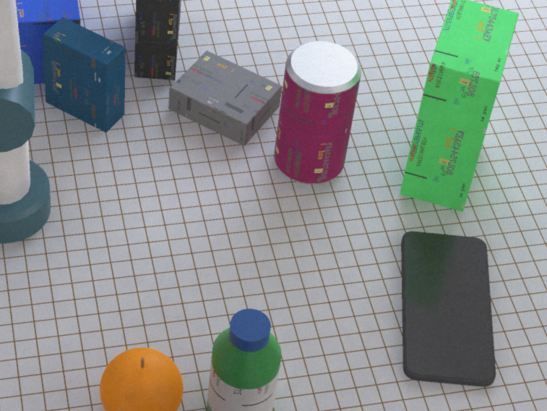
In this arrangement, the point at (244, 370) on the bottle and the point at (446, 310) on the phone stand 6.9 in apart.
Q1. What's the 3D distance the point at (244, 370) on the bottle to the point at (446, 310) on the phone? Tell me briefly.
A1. 6.9 in

